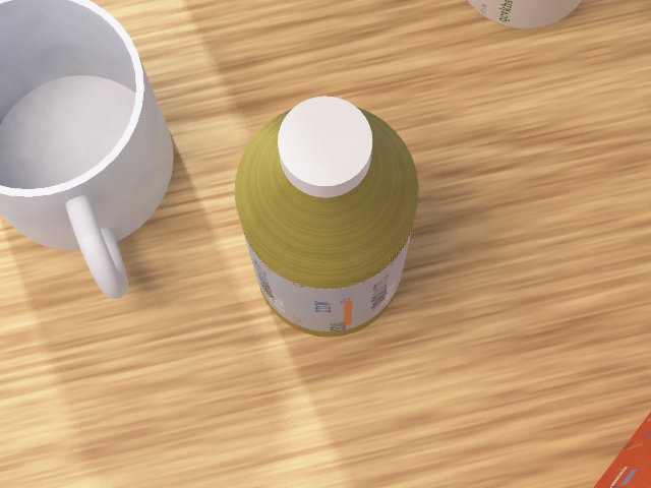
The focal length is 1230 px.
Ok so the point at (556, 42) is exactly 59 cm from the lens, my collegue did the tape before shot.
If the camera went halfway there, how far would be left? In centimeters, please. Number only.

29.5

